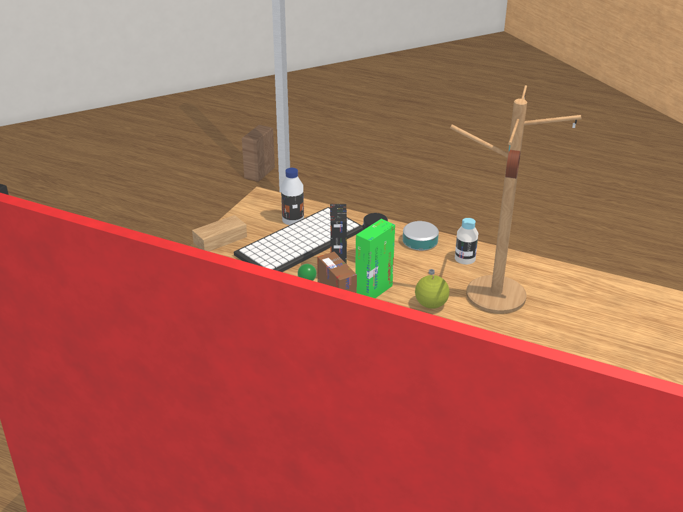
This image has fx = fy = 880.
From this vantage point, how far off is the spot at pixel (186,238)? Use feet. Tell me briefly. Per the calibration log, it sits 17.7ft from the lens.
Based on your figure, 17.7ft.
